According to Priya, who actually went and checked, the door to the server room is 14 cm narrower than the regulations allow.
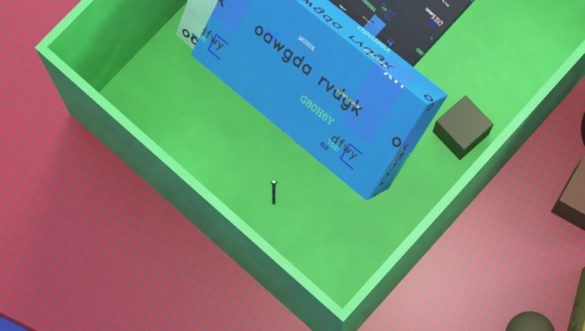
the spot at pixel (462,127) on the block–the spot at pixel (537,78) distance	9.2 cm.
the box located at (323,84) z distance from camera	107.5 cm.
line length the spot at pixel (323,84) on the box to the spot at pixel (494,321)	26.4 cm.
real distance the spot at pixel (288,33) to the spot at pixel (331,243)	21.1 cm.
